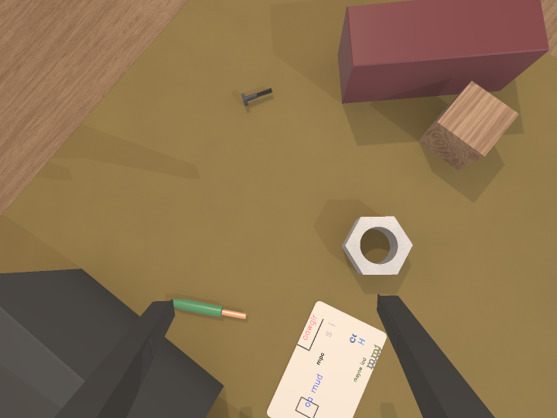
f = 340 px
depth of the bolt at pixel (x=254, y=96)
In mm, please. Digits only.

262

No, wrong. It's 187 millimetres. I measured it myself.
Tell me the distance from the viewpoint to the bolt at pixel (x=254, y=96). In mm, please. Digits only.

187

